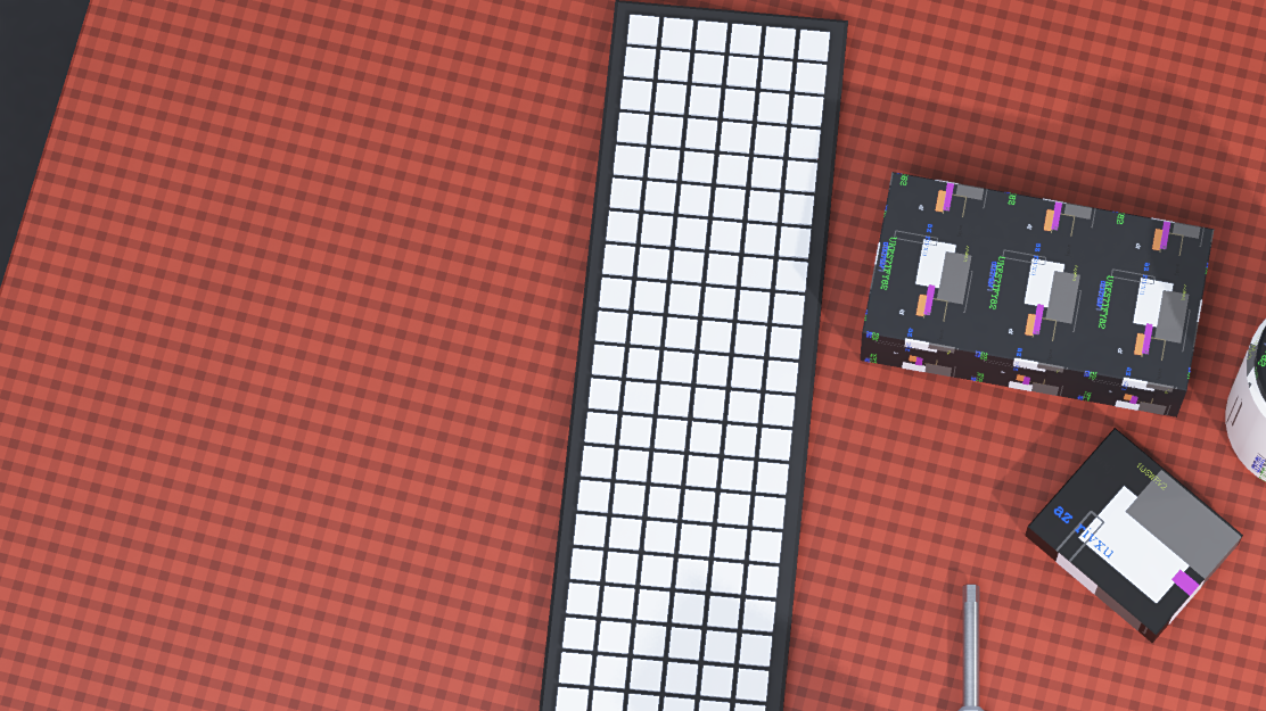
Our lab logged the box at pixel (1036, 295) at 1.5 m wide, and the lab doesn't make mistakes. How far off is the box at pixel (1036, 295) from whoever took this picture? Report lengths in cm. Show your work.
1.5 m can't be right, so I'll go by the picture.
Real size ~ 10.3 cm
Edge pixels: (1019, 388), (1053, 201)
Size in the image = sqrt((1053 - 1019)**2 + (388 - 201)**2) = 190 px
Focal length ~ 4320 px
Depth = focal length * real size / size in the image = 4320 * 10.3 / 190 = 234.2 cm
